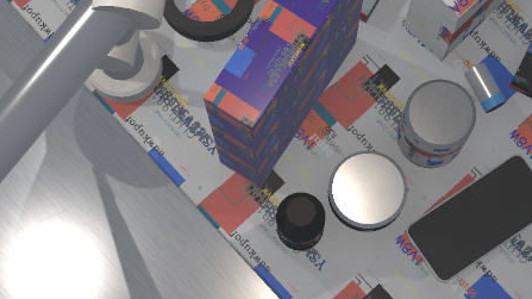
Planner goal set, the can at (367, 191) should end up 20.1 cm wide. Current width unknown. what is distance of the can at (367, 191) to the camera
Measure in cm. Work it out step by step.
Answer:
Real span ≈ 8.4 cm
Endpoints: (330, 178), (404, 203)
Span in pixels = √((404 − 330)² + (203 − 178)²) = 78 px
Focal length ≈ 1330 px
Distance = focal length × real span / span in pixels = 1330 × 8.4 / 78 = 143.2 cm
